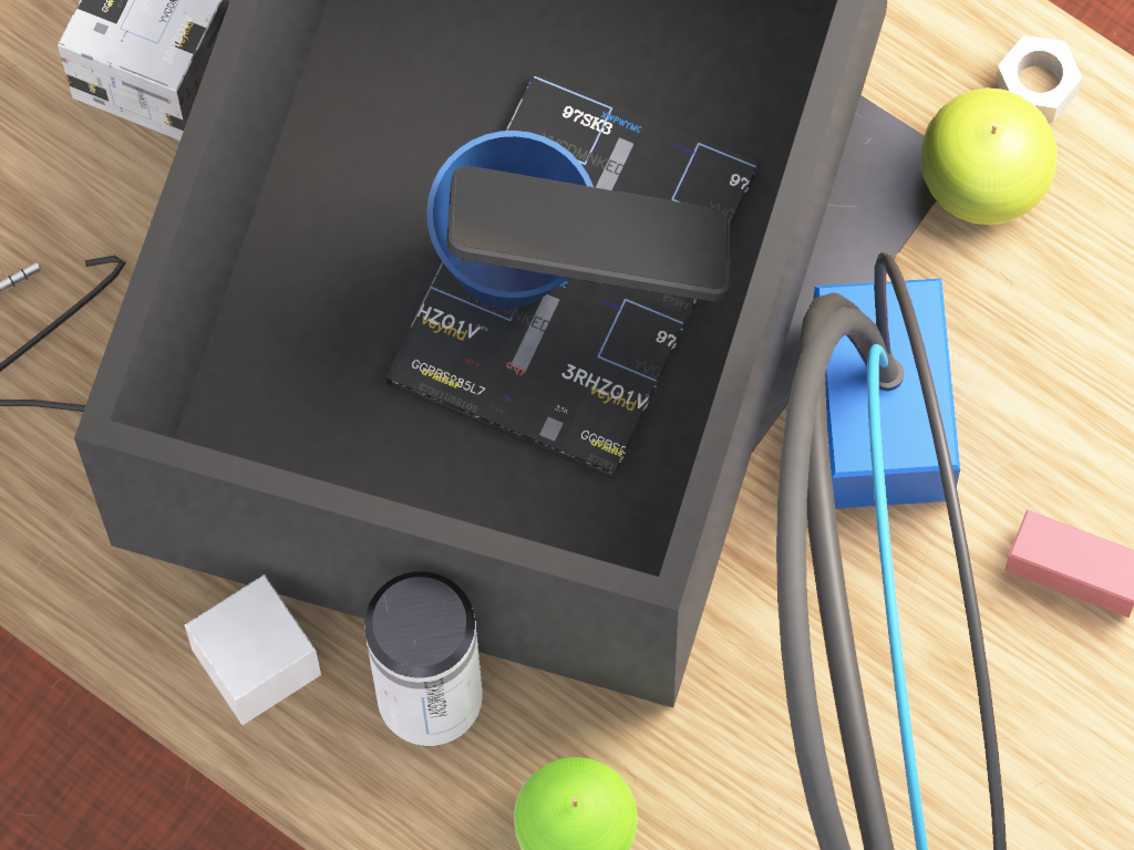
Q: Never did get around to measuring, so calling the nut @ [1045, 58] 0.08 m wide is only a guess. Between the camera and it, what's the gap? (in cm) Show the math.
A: Physical size ≈ 4.2 cm
Edge pixels: (1010, 51), (1076, 94)
Size in pixels = sqrt((1076 - 1010)^2 + (94 - 51)^2) = 79 px
Focal length ≈ 4560 px
Distance from the camera = focal length * physical size / size in pixels = 4560 * 4.2 / 79 = 242.4 cm
